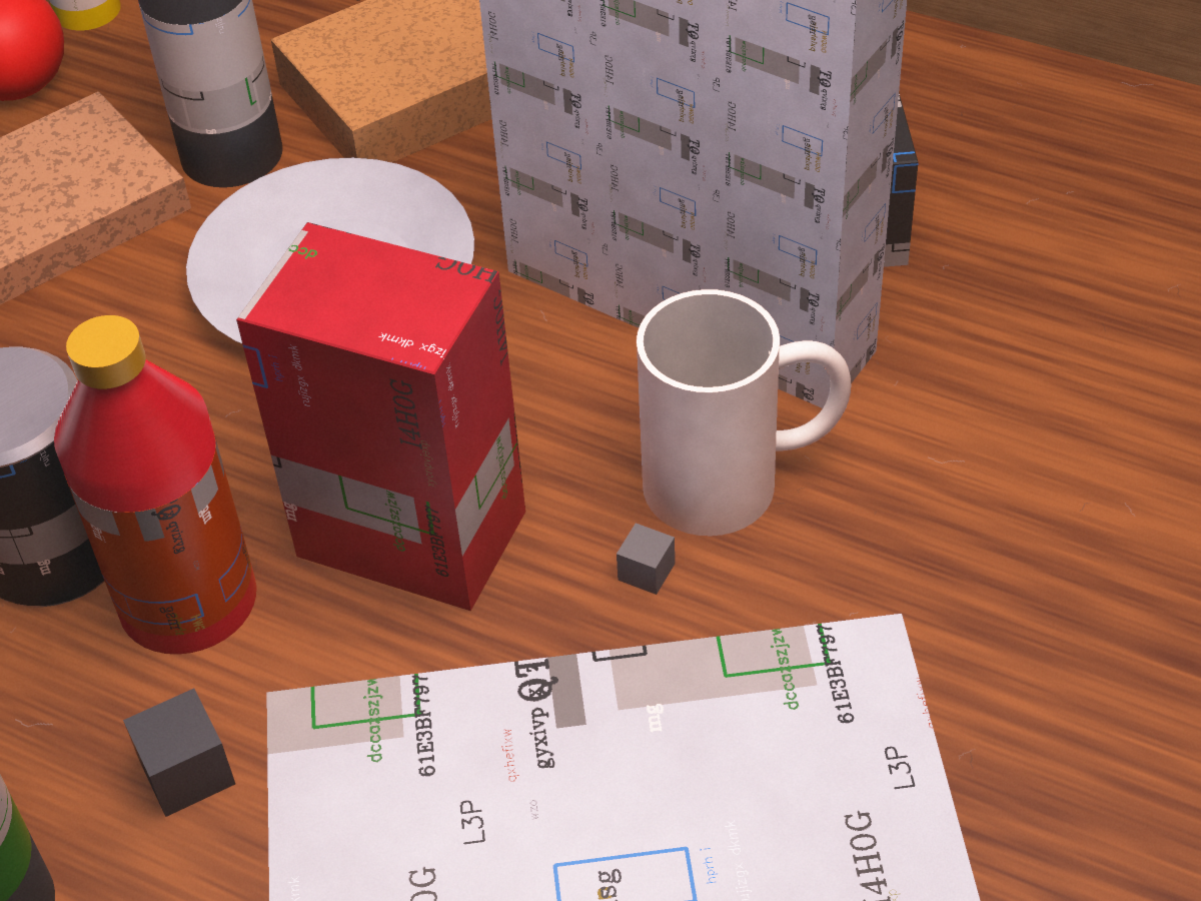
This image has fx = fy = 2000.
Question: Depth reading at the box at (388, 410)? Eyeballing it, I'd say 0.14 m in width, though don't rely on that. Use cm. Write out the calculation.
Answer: Real size ≈ 11.2 cm
Edge pixels: (265, 430), (512, 402)
Size in pixels = √((512 - 265)² + (430 - 402)²) = 249 px
Depth = focal length · real size / size in pixels = 2000 · 11.2 / 249 = 90.0 cm
